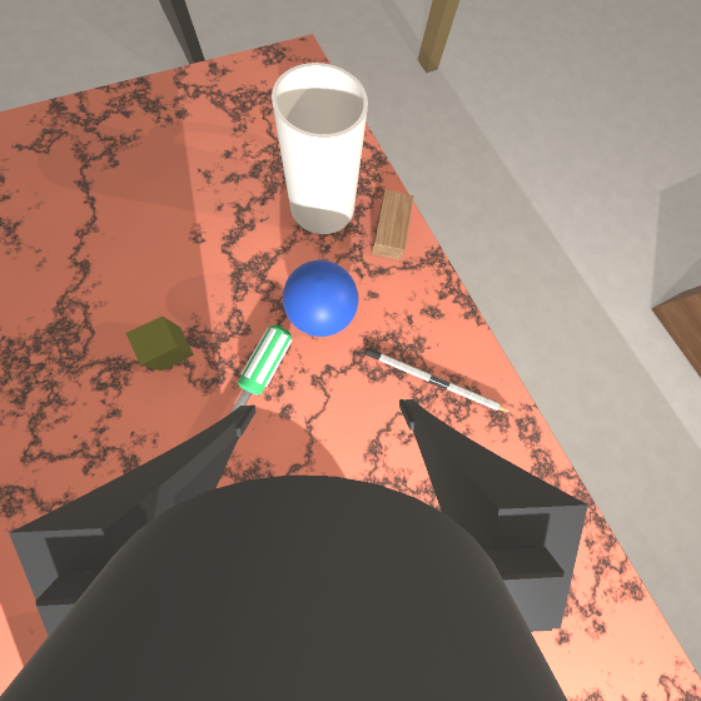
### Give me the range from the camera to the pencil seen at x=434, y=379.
Around 10.8 in

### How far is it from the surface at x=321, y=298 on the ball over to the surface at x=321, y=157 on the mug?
Around 4.2 in

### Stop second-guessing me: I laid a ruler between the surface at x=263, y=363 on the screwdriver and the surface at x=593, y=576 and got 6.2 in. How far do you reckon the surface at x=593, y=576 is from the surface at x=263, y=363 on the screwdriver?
6.2 in

